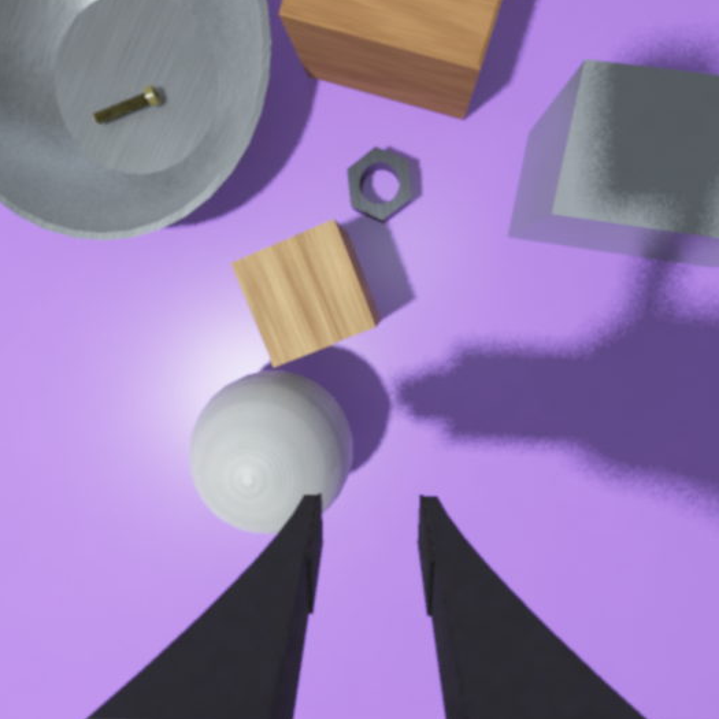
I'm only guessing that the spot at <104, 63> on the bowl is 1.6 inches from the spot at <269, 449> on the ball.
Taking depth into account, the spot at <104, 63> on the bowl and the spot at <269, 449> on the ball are 7.4 inches apart.
